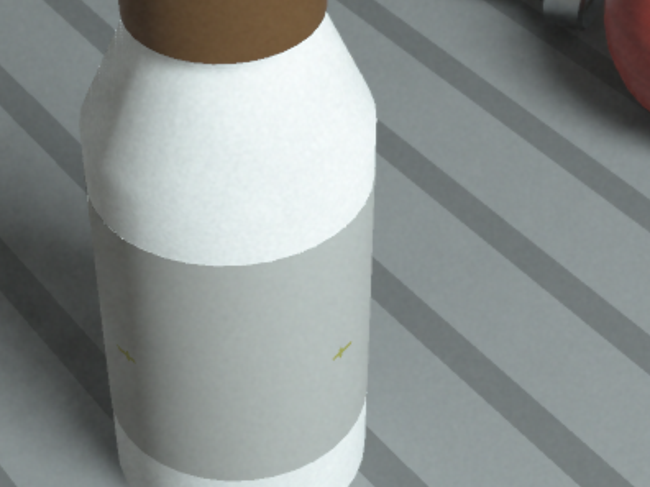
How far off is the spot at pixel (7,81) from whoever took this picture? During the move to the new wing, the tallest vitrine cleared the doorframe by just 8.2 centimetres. About 37.6 centimetres
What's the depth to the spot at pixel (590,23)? About 39.3 centimetres
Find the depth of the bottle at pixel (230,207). About 22.8 centimetres
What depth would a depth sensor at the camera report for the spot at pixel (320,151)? About 23.1 centimetres
